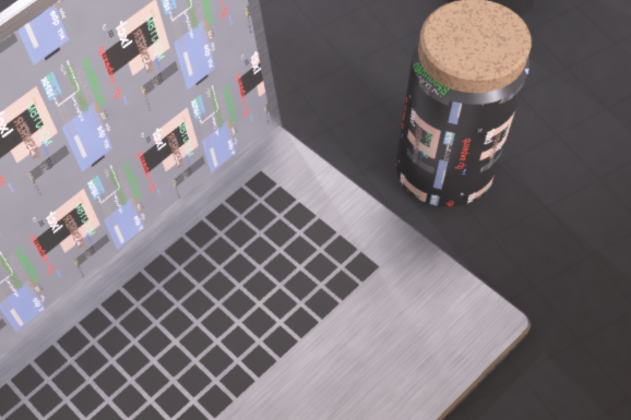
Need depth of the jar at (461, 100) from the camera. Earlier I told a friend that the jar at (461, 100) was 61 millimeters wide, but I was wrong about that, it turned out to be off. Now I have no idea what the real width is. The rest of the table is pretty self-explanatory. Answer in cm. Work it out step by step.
True size ≈ 6.6 cm
Edge pixels: (407, 85), (512, 119)
Size in the image = √((512 - 407)² + (119 - 85)²) = 110 px
Focal length ≈ 920 px
Depth = focal length × true size / size in the image = 920 × 6.6 / 110 = 55.2 cm
